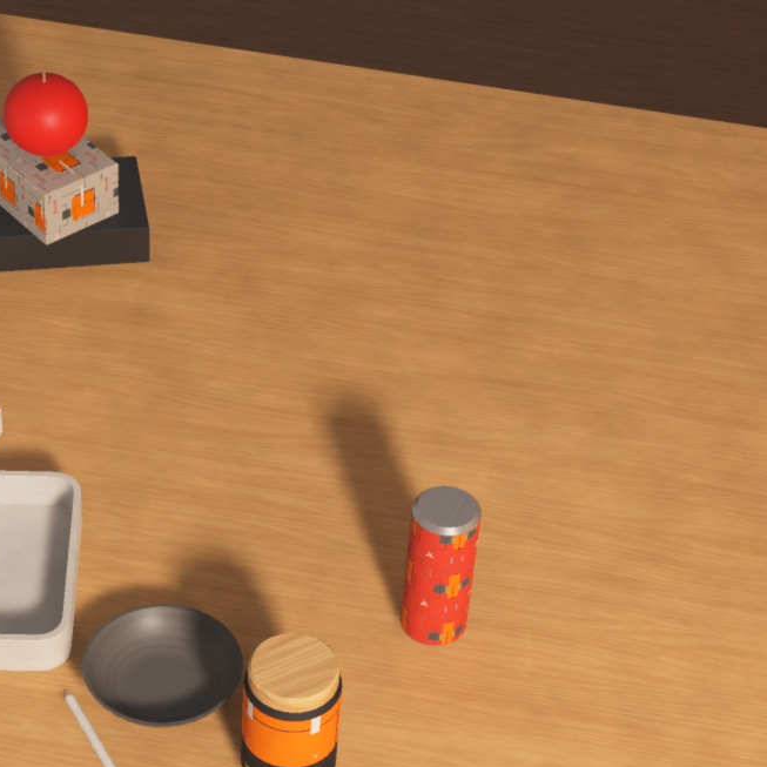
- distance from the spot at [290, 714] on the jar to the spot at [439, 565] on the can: 0.19 m.
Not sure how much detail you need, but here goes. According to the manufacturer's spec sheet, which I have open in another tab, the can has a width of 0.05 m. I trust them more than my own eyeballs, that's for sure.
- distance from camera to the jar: 1.59 m.
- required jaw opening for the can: 0.05 m.
